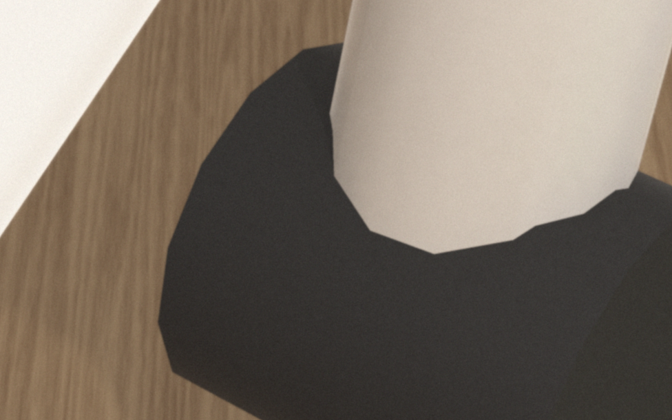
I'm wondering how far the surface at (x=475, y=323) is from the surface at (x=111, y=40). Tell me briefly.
Approximately 10 inches.
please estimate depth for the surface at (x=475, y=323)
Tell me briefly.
22 inches or so.
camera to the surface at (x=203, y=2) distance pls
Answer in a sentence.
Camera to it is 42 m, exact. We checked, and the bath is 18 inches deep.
42 m can't be right. It looks like about 42 inches.
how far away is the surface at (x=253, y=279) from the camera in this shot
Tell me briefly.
Depth: 23 inches.
